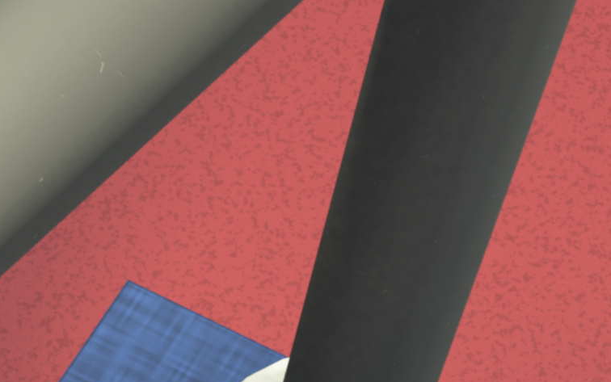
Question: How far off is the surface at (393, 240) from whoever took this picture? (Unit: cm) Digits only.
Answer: 84.5

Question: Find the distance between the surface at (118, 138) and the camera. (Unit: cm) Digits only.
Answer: 67.5

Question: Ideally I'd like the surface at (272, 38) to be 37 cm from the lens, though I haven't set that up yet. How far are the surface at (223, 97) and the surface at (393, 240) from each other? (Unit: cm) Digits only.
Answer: 160

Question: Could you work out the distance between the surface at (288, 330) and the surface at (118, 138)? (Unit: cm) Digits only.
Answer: 162.7

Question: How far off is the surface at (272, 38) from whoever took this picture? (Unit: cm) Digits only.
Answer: 247.9

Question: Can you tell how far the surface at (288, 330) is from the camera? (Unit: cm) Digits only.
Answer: 229.5

